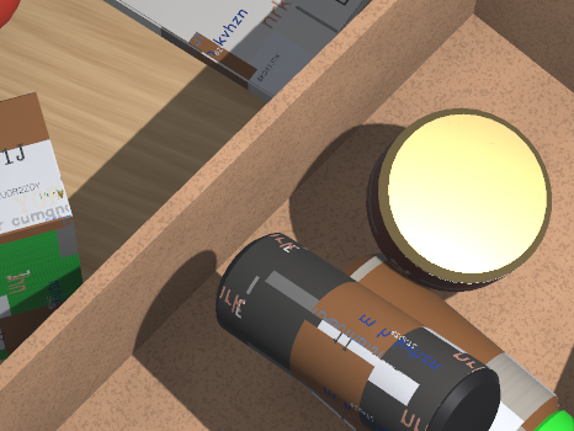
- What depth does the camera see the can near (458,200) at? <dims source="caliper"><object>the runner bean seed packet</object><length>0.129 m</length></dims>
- 1.144 m
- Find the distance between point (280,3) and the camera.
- 1.282 m
